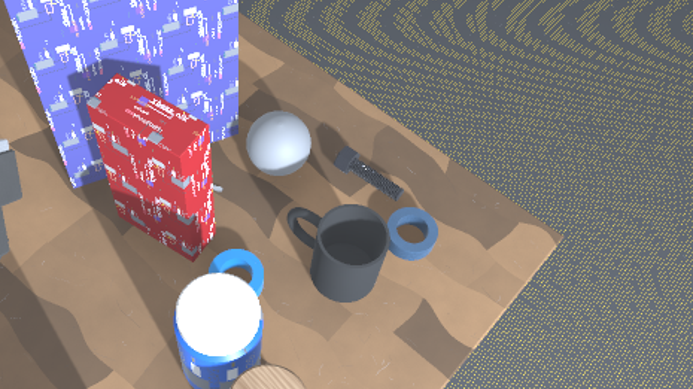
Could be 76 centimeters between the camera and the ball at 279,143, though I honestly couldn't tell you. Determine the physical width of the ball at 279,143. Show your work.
Distance from the camera ≈ 75.0 cm
Edge pixels: (256, 120), (301, 166)
Size in pixels = sqrt((301 - 256)^2 + (166 - 120)^2) = 64 px
Focal length ≈ 740 px
Real size = distance from the camera * size in pixels / focal length = 75.0 * 64 / 740 = 6.5 cm
